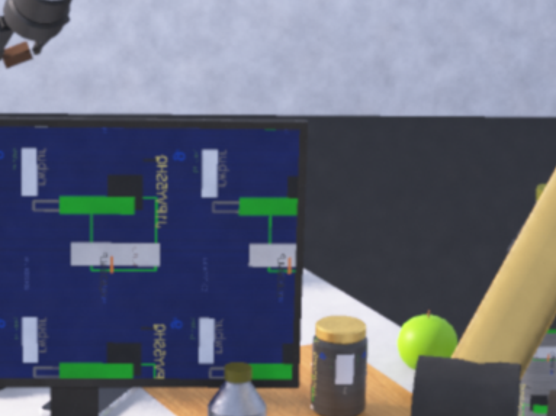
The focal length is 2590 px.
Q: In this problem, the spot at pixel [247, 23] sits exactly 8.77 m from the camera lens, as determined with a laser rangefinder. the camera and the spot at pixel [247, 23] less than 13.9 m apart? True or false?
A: True.
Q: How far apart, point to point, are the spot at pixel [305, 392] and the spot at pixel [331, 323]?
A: 0.17 m.
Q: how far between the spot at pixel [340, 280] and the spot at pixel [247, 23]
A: 1.7 m.
